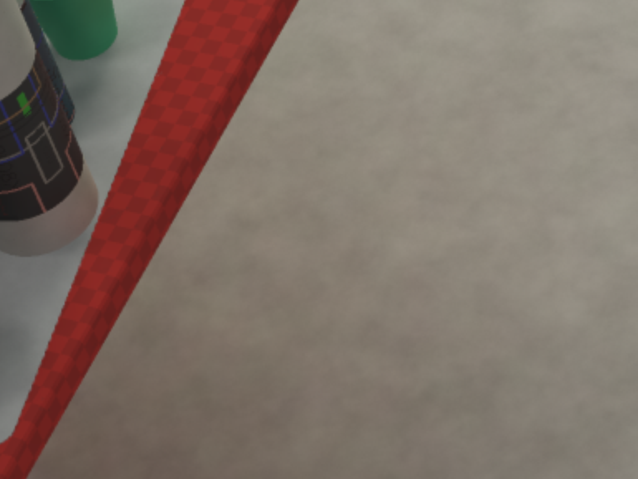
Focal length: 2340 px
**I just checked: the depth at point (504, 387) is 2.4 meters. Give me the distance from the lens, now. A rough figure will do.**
The camera is 2.4 meters from point (504, 387).

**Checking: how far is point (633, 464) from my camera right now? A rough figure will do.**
Depth: 2.3 meters.

